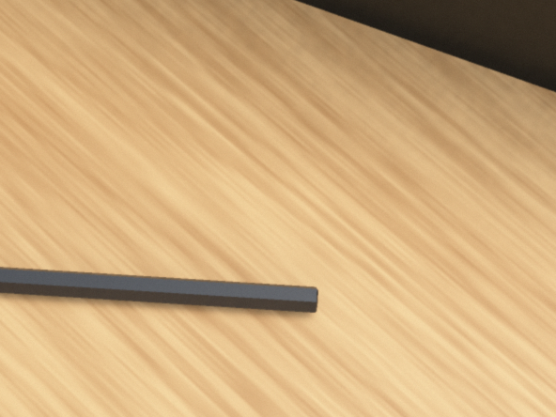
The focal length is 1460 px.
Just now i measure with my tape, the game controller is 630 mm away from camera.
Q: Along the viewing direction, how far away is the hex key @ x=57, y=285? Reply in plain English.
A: Approximately 235 mm.
